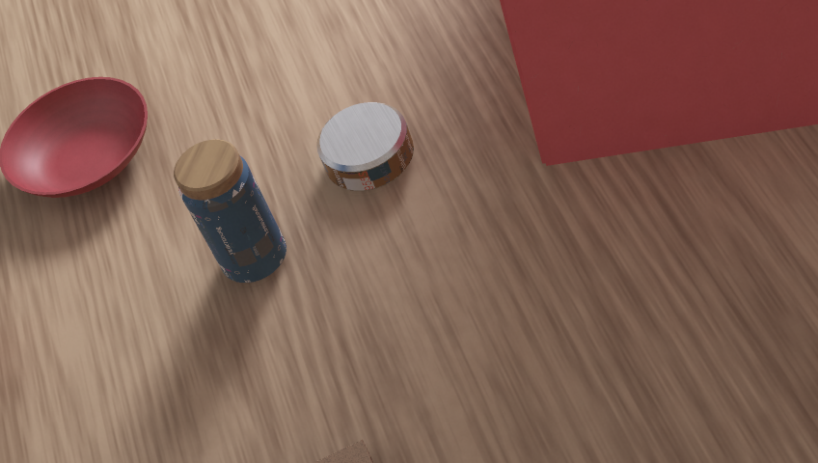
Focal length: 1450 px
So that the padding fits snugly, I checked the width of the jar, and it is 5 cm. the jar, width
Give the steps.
True span = 5.0 cm (your figure)
So the width is 5.0 cm.
